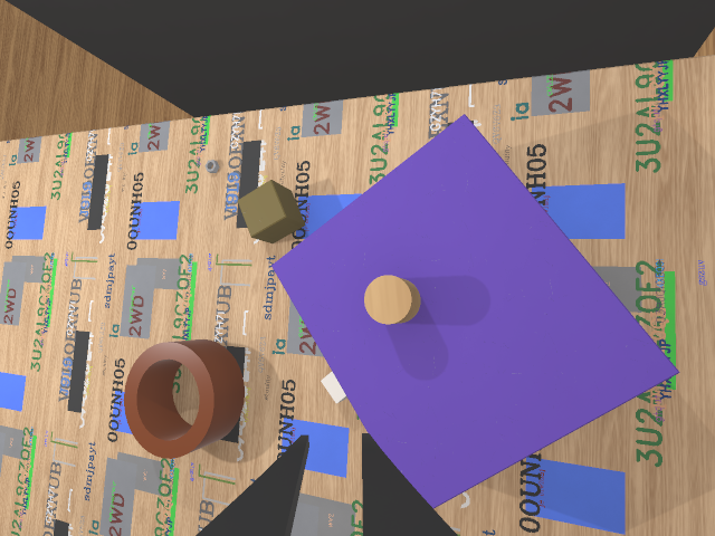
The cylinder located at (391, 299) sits 270 millimetres from the camera.
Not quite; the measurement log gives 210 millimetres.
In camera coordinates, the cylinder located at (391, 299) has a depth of 210 millimetres.
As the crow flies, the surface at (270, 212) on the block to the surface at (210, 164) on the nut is 102 millimetres.
